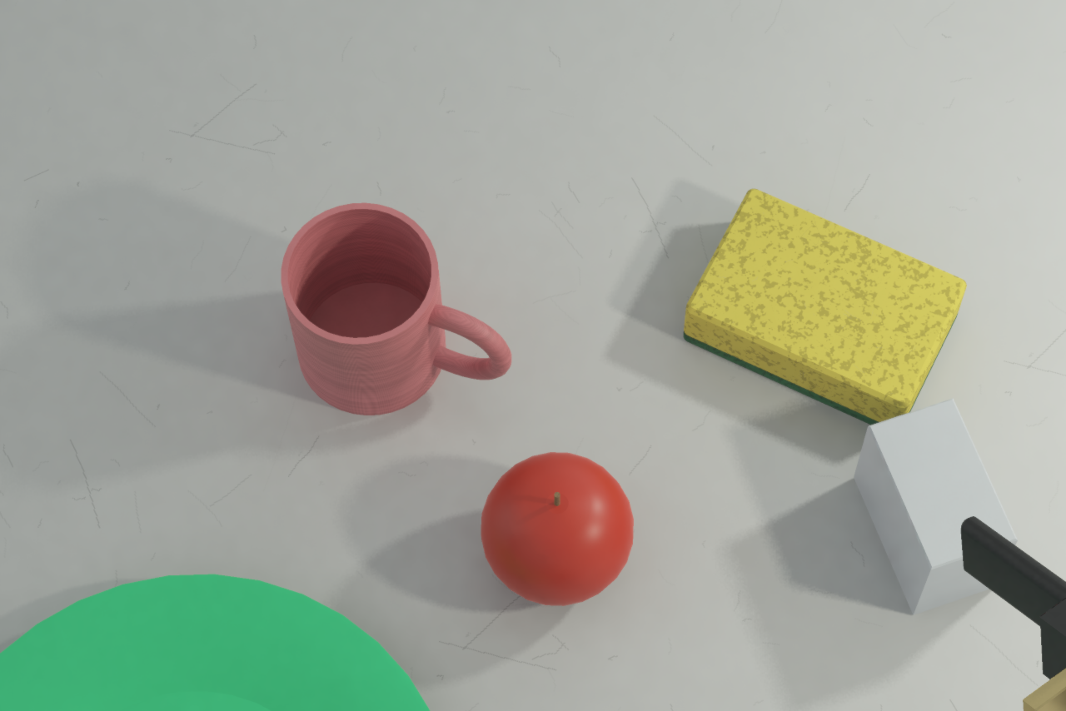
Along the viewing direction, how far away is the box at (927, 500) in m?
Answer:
1.09
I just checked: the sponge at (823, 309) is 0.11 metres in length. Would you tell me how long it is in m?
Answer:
0.11
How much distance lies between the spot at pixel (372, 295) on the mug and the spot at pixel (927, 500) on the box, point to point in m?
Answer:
0.28
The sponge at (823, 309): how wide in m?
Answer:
0.08
